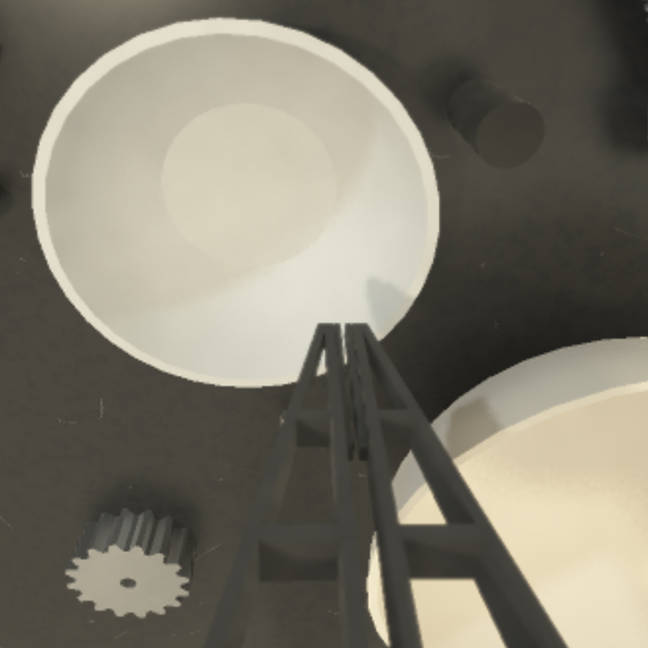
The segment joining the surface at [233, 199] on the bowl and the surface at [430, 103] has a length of 2.6 inches.
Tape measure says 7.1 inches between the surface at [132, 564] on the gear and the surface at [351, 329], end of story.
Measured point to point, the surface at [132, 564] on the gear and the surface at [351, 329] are 7.1 inches apart.
